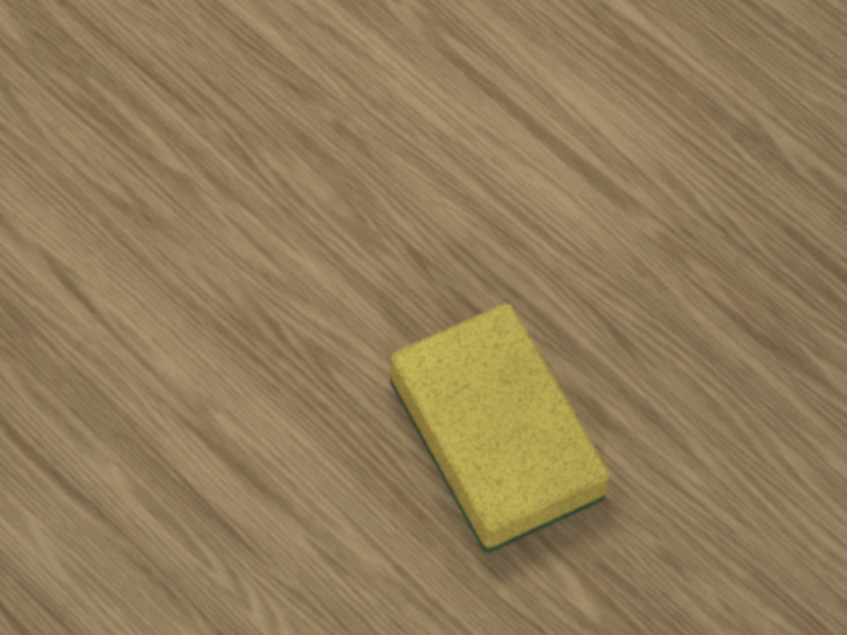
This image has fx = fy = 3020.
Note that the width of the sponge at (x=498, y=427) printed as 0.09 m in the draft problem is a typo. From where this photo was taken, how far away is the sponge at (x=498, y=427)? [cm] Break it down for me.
Real size ≈ 7.7 cm
Endpoints: (435, 461), (562, 391)
Size in the image = √((562 - 435)² + (461 - 391)²) = 145 px
Depth = focal length · real size / size in the image = 3020 · 7.7 / 145 = 160.4 cm
